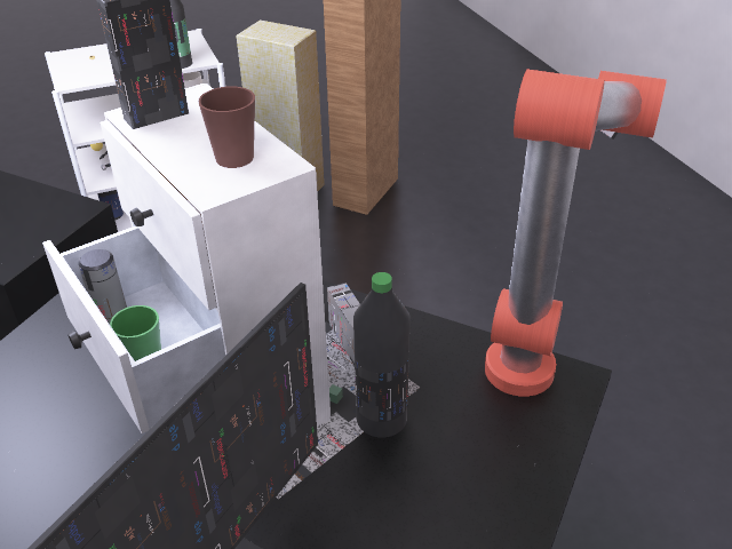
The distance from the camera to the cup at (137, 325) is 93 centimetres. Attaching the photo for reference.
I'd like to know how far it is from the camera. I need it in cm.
93
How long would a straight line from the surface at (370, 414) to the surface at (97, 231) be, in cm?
120.6
